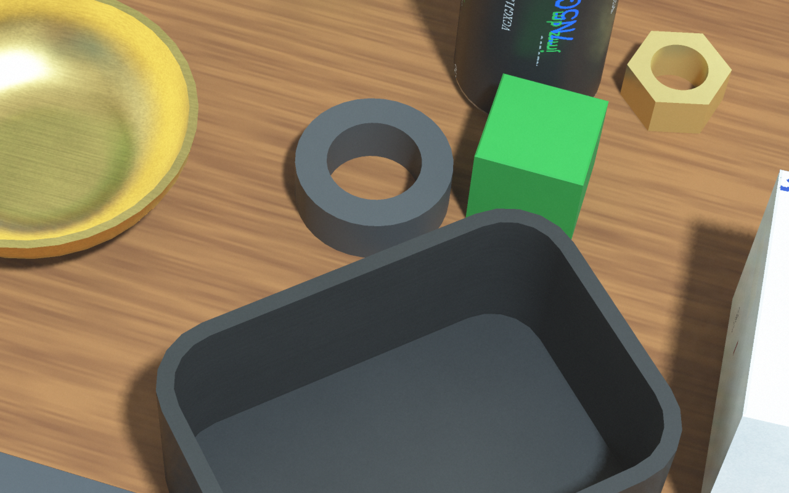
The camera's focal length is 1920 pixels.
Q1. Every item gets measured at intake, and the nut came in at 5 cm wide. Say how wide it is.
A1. 5 cm

